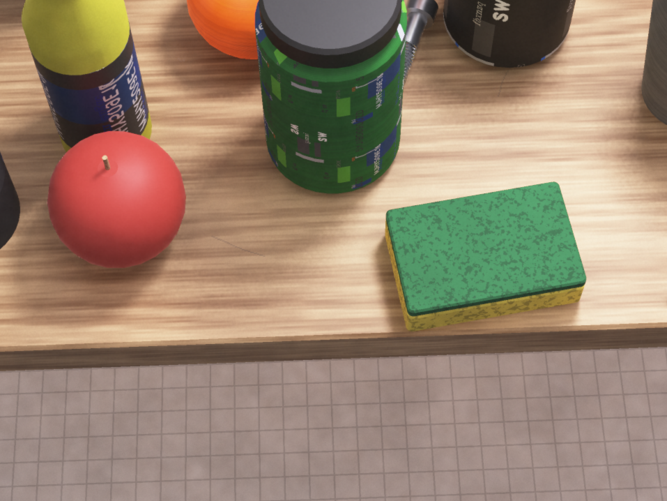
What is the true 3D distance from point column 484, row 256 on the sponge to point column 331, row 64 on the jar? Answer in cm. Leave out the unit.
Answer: 13
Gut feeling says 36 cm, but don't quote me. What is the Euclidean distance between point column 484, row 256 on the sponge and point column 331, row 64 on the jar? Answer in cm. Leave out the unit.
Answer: 13
